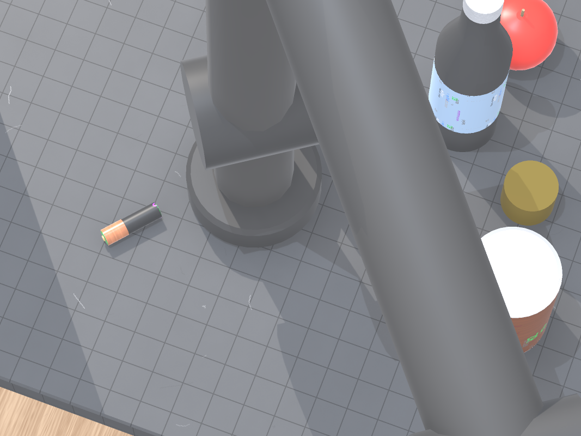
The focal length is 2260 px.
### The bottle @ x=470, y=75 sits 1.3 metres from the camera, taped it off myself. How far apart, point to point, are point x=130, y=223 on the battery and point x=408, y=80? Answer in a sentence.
I get 0.5 metres.

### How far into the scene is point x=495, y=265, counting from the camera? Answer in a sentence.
It's 1.29 metres away.

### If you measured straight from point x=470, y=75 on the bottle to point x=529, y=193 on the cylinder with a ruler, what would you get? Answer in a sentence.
I get 0.1 metres.

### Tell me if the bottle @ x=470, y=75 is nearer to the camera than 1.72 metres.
Yes

